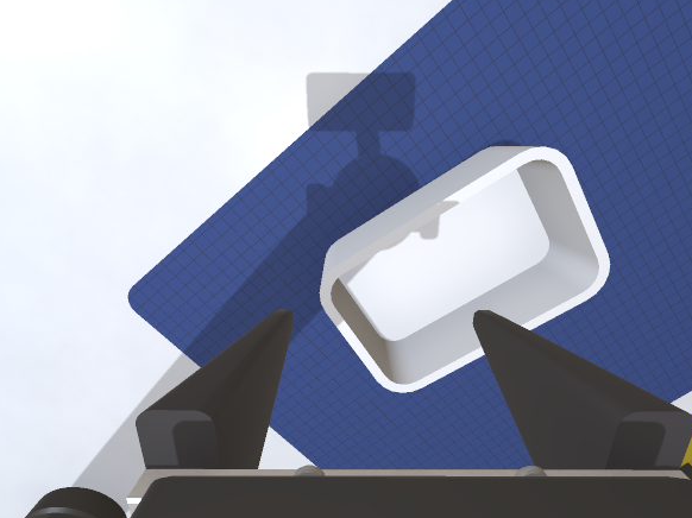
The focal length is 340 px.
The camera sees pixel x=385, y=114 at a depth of 24cm.
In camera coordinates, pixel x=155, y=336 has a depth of 30cm.
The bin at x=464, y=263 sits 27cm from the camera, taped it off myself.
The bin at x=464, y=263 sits 27cm from the camera.
